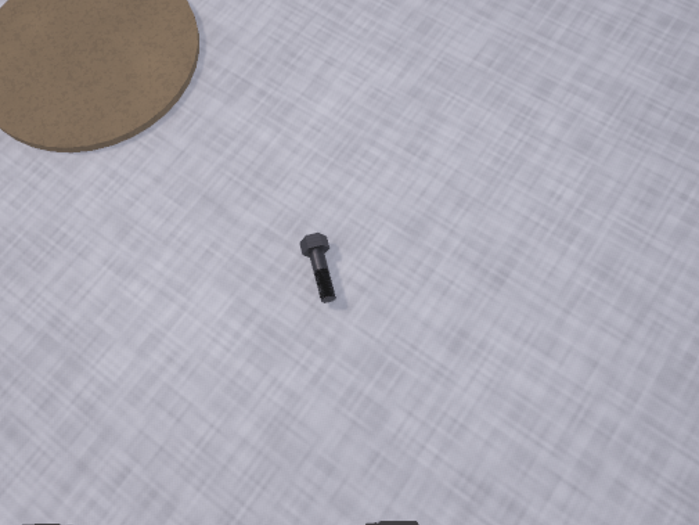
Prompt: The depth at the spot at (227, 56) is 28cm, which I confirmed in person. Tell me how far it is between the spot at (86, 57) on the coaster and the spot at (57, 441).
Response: Straight line: 16.3cm.

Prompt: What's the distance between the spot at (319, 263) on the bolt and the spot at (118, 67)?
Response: Straight line: 12.8cm.

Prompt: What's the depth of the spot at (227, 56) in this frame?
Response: You said it's 28cm.

